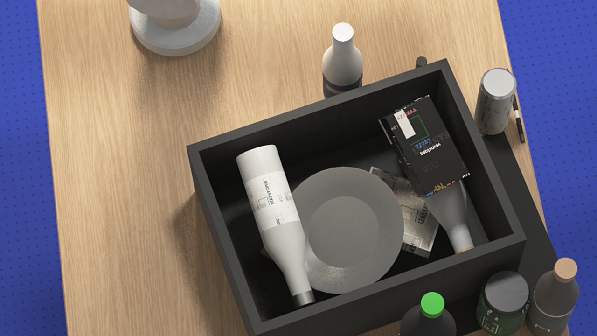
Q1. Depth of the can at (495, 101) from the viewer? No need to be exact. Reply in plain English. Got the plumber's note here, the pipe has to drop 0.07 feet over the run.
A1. Measured from the camera, the can at (495, 101) is 8 feet away.

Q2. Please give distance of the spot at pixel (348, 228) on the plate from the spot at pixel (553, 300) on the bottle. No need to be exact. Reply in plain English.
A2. The segment joining the spot at pixel (348, 228) on the plate and the spot at pixel (553, 300) on the bottle has a length of 1 foot.

